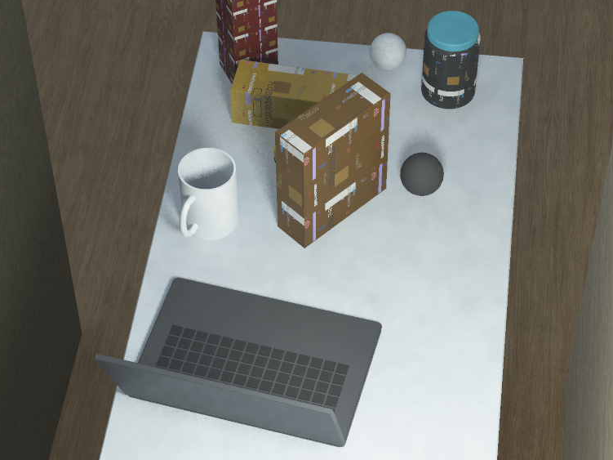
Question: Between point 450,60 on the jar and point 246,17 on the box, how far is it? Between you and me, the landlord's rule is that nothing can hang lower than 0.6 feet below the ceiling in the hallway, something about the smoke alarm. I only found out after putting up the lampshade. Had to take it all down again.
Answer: 1.1 feet

